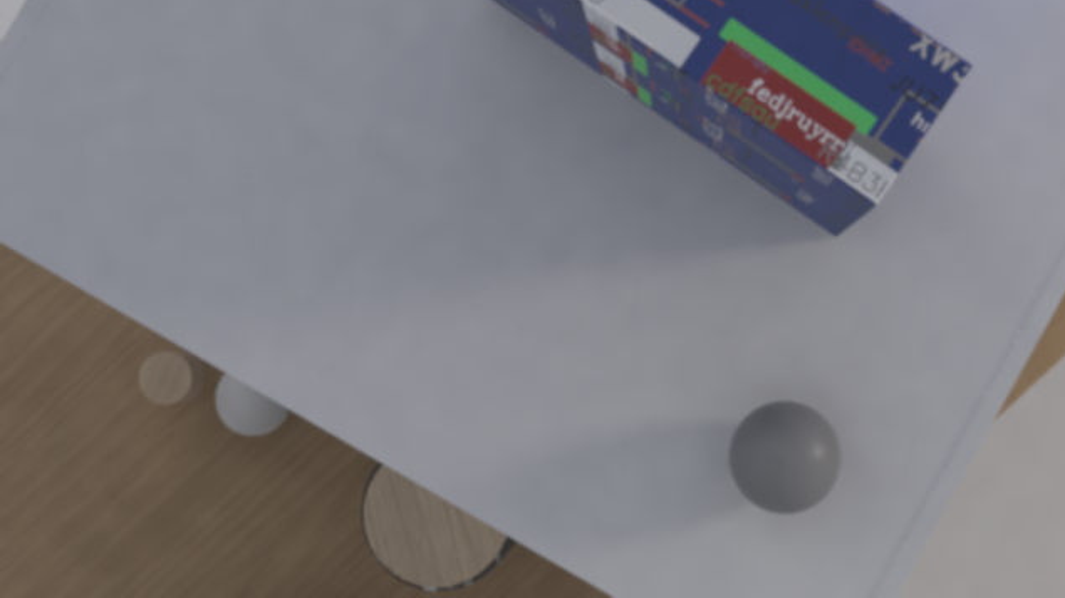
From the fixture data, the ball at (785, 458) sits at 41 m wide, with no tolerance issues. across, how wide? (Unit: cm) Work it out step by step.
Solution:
41 m can't be right, so I'll go by the picture.
Depth ≈ 101.3 cm
Endpoints: (730, 457), (841, 457)
Size in pixels = 841 - 730 = 111 px
Focal length ≈ 2700 px
True size = depth · size in pixels / focal length = 101.3 · 111 / 2700 = 4.2 cm
